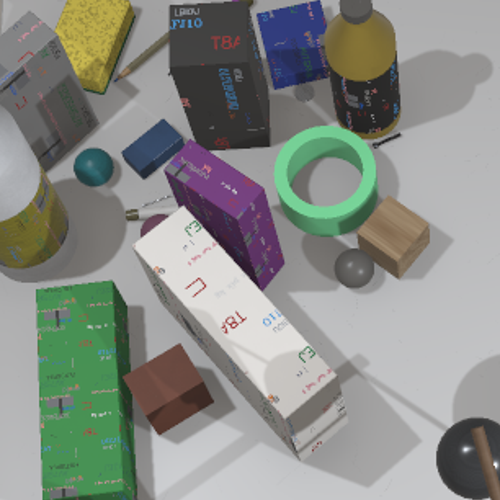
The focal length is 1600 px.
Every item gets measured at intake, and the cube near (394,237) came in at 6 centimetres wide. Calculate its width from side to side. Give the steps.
Physical span ~ 6.0 cm (from the question)
So the width is 6.0 cm.
